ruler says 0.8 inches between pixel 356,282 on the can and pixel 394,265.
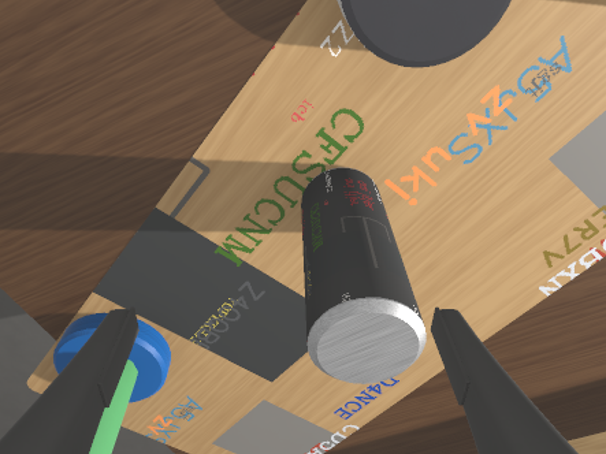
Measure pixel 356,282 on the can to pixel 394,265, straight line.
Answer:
0.8 inches.
